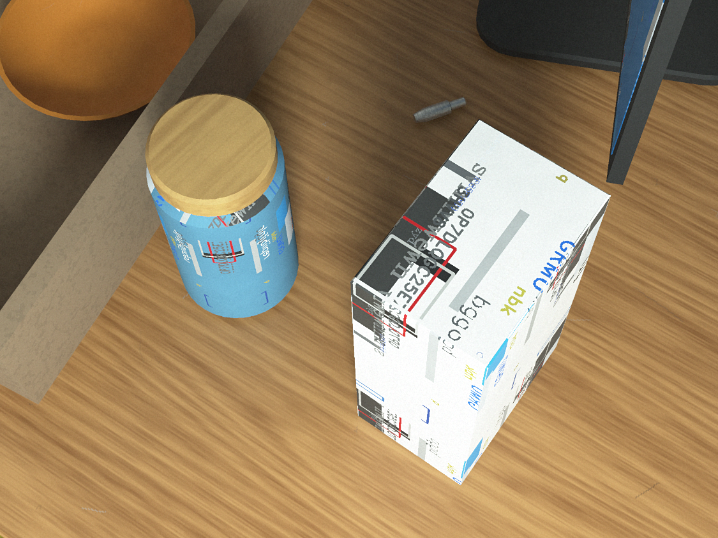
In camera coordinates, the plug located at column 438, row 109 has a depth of 71.3 centimetres.
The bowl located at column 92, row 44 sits 73.9 centimetres from the camera.
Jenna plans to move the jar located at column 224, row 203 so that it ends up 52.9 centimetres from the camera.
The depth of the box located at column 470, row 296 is 47.8 centimetres.
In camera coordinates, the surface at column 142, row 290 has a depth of 67.4 centimetres.
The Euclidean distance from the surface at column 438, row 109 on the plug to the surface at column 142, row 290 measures 20.6 centimetres.
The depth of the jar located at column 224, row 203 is 54.6 centimetres.
